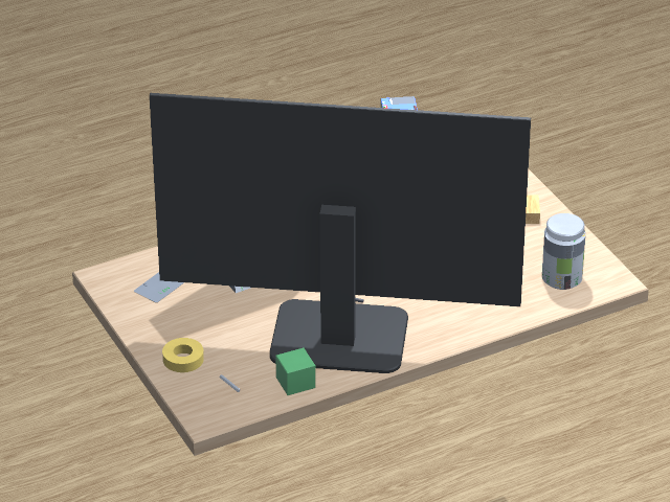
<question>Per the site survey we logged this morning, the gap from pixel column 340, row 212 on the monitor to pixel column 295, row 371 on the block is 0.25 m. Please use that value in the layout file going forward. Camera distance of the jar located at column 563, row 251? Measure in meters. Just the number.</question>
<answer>3.95</answer>
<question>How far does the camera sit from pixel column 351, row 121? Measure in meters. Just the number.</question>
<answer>3.65</answer>
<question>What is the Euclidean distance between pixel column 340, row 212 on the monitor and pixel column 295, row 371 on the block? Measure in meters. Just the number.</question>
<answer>0.25</answer>
